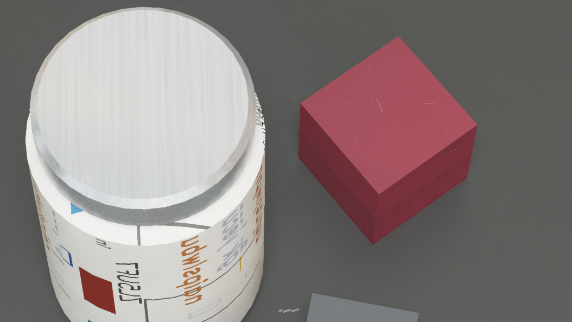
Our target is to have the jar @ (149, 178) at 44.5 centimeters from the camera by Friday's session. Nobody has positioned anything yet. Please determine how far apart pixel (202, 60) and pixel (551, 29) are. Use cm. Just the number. 17.4
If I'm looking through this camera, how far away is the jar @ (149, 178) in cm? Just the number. 62.2
